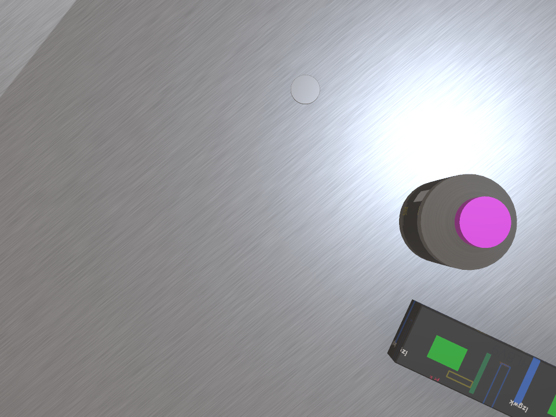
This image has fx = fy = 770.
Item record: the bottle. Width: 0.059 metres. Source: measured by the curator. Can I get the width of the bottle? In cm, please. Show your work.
True size ≈ 5.9 cm (as stated)
No estimate is needed, so the answer is 5.9 cm.
